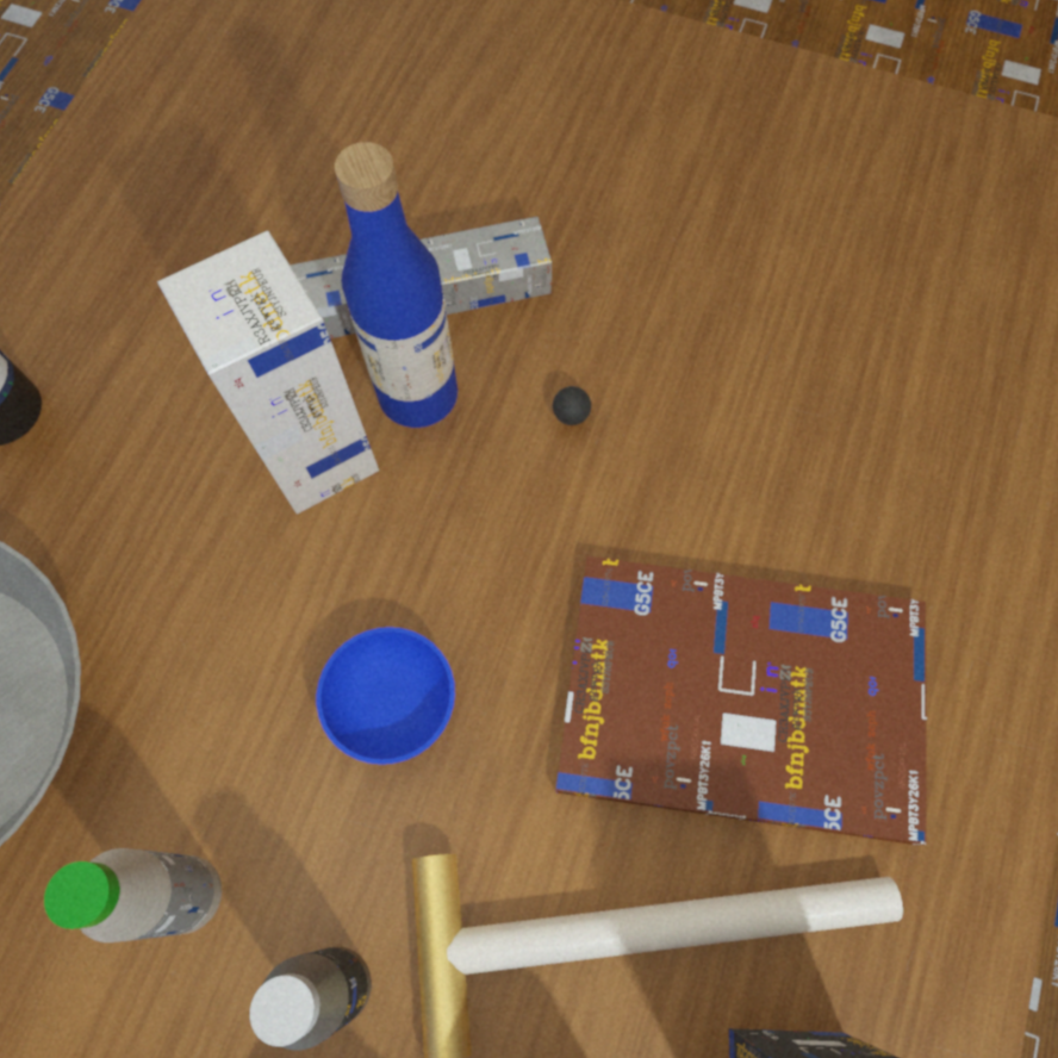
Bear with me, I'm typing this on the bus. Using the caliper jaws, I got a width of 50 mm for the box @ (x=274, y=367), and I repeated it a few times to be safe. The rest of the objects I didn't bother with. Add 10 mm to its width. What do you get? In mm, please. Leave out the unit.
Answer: 60
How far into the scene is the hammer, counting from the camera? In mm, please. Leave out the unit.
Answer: 417
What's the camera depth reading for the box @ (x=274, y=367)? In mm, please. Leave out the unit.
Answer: 389
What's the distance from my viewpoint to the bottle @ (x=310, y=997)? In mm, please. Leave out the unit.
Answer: 340
